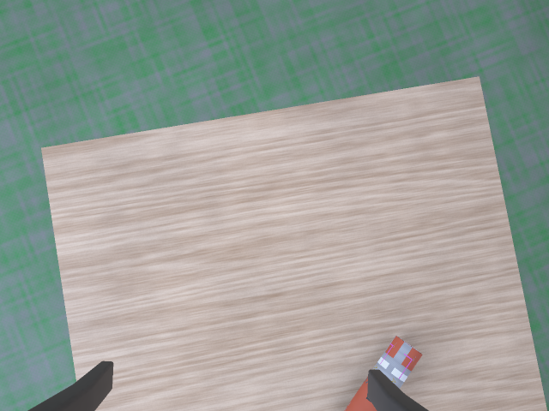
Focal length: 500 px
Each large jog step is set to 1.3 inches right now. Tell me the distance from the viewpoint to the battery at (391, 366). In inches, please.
11

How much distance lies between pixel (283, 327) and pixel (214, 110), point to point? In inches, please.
6

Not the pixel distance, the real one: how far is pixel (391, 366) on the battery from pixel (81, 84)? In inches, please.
10

